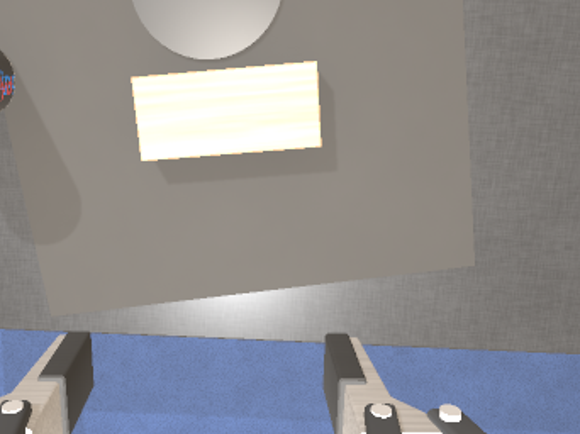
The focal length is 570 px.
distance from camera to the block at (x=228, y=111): 35.9 cm
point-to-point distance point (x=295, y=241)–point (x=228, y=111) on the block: 11.3 cm
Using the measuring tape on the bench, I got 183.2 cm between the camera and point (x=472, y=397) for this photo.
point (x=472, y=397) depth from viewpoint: 183.2 cm
